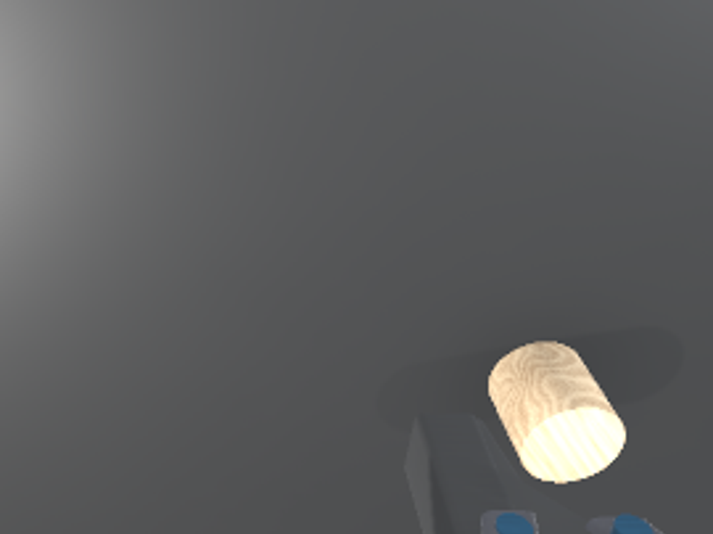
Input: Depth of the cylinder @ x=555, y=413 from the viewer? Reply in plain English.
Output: The range from the camera to the cylinder @ x=555, y=413 is 12.3 inches.
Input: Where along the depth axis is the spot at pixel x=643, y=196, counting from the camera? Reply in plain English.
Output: The camera sees the spot at pixel x=643, y=196 at a depth of 12.3 inches.
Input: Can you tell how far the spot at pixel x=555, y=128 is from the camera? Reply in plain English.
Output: The spot at pixel x=555, y=128 has a depth from the camera of 11.4 inches.
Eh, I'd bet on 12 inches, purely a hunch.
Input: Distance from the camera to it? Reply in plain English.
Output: Measured from the camera, the spot at pixel x=555, y=128 is 11.4 inches away.
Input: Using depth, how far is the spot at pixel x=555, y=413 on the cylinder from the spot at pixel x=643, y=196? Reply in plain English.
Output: A string stretched from the spot at pixel x=555, y=413 on the cylinder to the spot at pixel x=643, y=196 would measure 3.3 inches.
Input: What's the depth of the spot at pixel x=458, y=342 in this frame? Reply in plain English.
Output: The depth of the spot at pixel x=458, y=342 is 13.3 inches.
